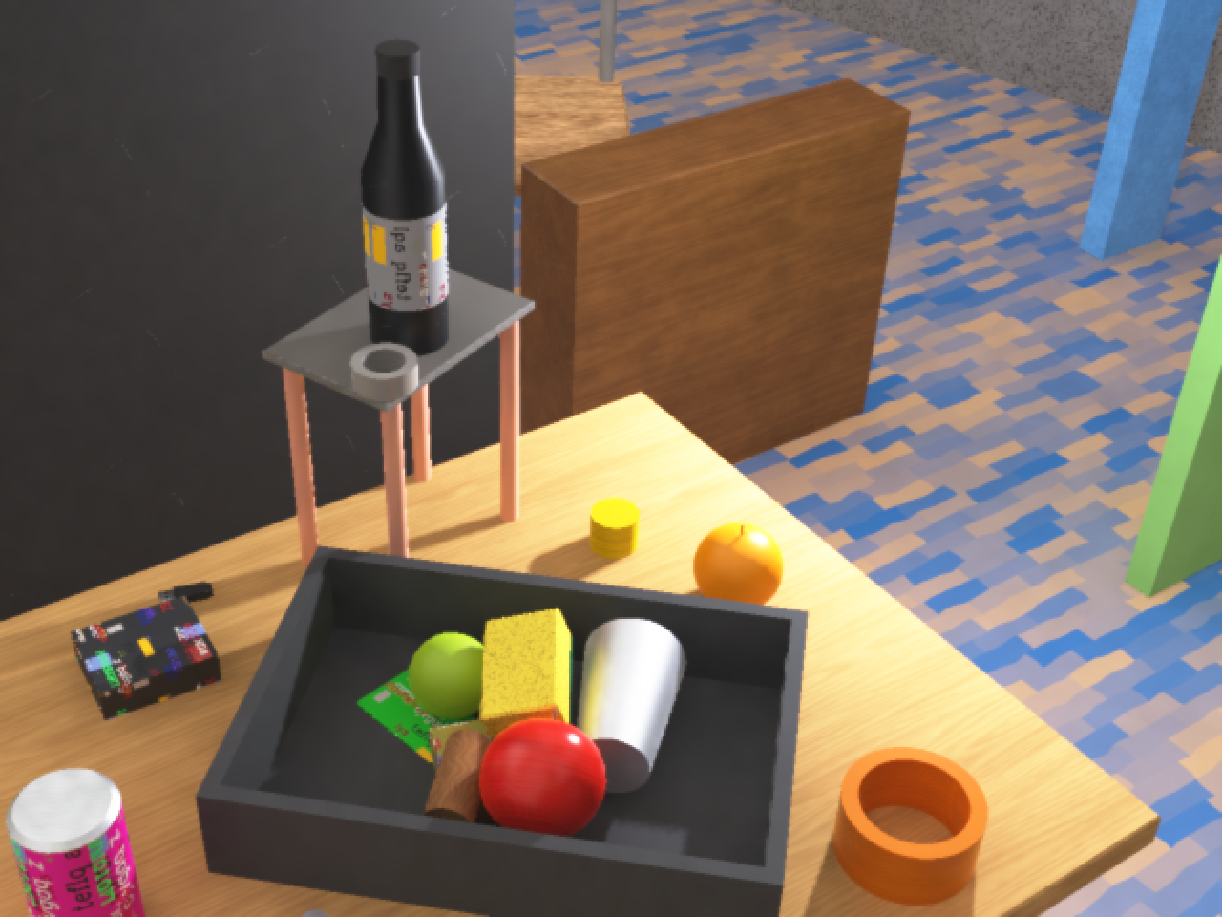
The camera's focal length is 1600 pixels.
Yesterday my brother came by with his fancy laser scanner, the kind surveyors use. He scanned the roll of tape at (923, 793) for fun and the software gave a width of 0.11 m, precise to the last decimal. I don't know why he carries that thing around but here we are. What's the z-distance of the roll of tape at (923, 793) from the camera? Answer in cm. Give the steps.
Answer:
Physical span ~ 11.0 cm (from the question)
Edges: (839, 808), (980, 844)
Span in the image = sqrt((980 - 839)**2 + (844 - 808)**2) = 146 px
Depth = focal length * physical span / span in the image = 1600 * 11.0 / 146 = 120.5 cm
